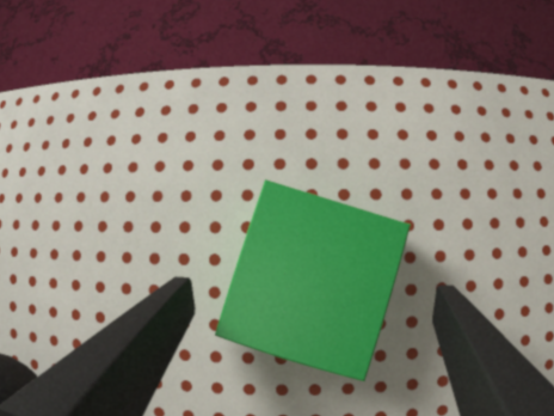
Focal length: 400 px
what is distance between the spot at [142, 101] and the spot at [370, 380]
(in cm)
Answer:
18.5 centimeters
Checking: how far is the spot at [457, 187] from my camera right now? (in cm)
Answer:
18.6 centimeters
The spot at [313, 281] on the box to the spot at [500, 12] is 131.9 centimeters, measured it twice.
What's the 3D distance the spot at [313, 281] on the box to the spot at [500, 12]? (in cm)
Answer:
131.9 centimeters
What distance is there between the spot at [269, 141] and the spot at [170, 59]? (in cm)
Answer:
103.3 centimeters
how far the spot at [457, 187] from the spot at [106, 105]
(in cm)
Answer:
19.4 centimeters
